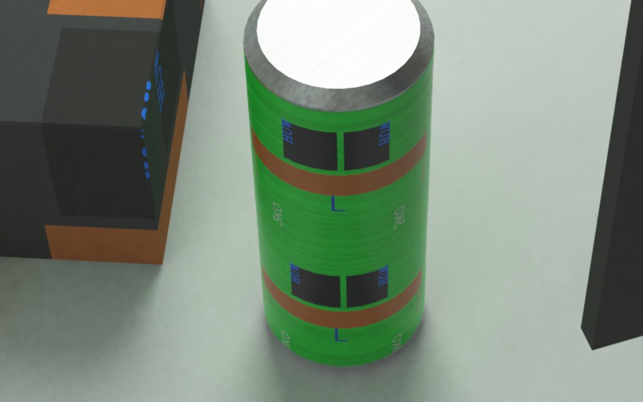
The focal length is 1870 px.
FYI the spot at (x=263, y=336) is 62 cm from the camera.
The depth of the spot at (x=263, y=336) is 62 cm.
